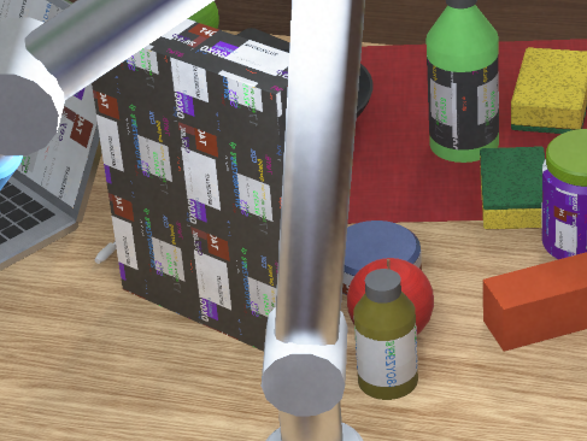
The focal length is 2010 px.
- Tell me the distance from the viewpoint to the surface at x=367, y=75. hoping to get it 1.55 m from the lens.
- 2.07 m.
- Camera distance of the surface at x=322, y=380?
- Depth: 1.53 m.
